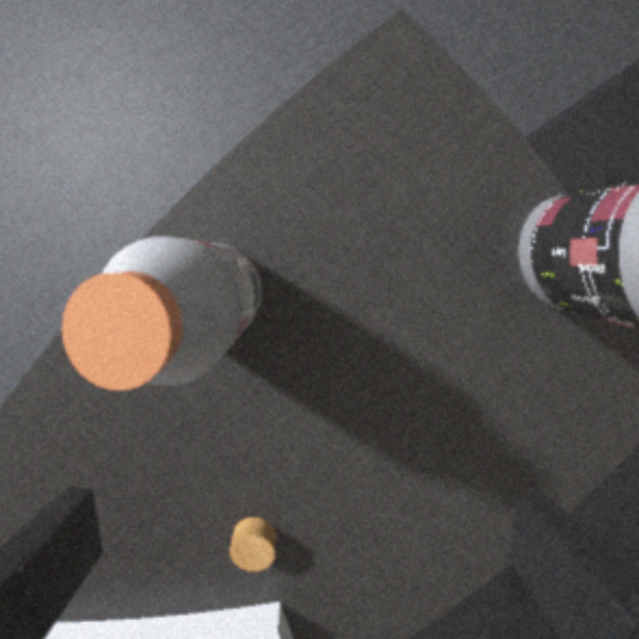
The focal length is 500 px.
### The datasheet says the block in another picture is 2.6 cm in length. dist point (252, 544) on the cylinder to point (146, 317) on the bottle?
19 cm

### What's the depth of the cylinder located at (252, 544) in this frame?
26 cm

